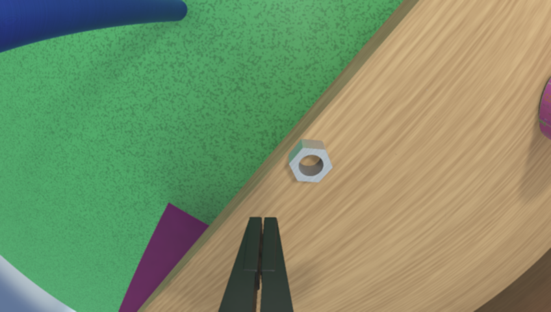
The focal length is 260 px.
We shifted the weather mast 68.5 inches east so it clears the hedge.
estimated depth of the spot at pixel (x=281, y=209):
8.2 inches.
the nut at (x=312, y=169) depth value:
7.1 inches.
